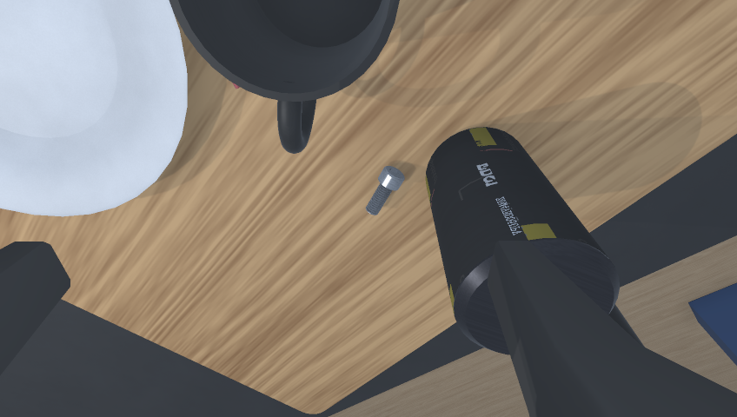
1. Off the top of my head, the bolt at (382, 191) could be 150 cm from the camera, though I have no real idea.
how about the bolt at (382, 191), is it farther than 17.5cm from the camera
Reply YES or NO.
YES
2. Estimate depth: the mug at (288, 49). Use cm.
about 19.6cm
